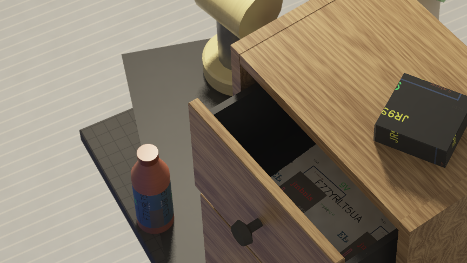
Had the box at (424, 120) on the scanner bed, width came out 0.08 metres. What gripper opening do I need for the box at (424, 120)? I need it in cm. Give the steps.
True span ≈ 8.0 cm, as given
Answer: 8.0 cm
